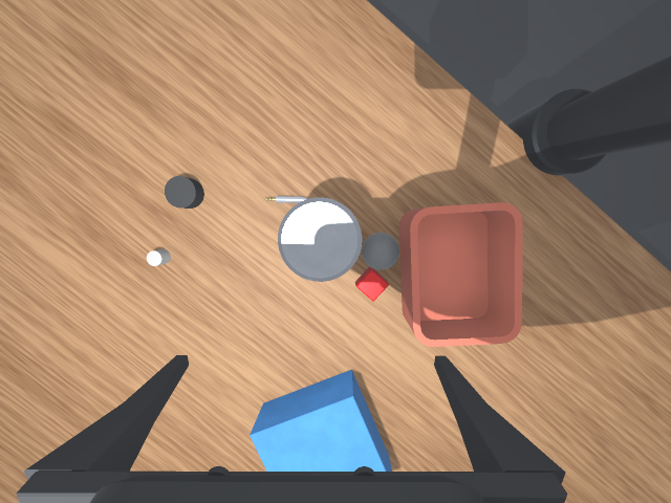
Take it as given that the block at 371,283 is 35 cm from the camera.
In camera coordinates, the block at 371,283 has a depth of 35 cm.
